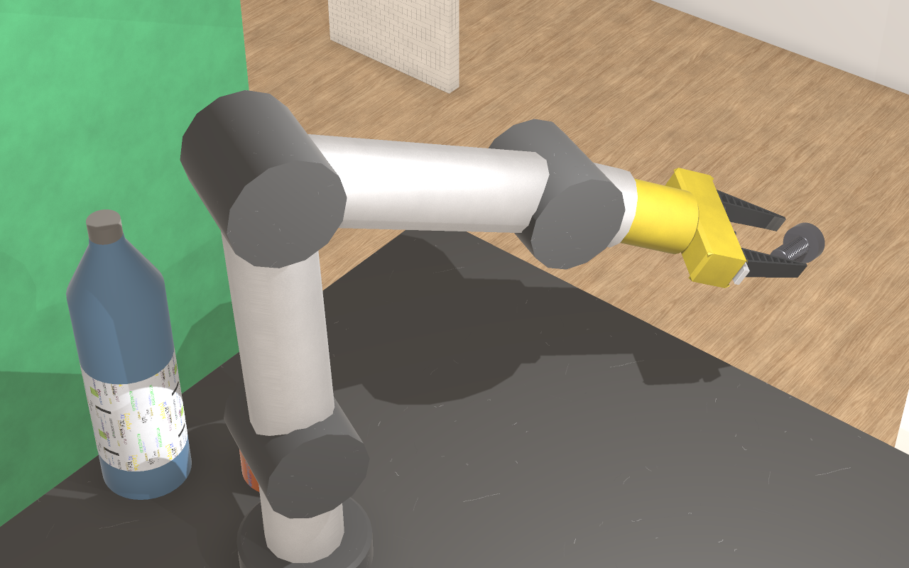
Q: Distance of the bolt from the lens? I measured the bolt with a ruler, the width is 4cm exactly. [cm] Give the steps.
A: Actual size = 4.0 cm (from the question)
Opposite edges: (784, 237), (823, 247)
Size in the image = √((823 - 784)² + (247 - 237)²) = 40 px
Focal length ≈ 1620 px
Distance = focal length · actual size / size in the image = 1620 · 4.0 / 40 = 162.0 cm
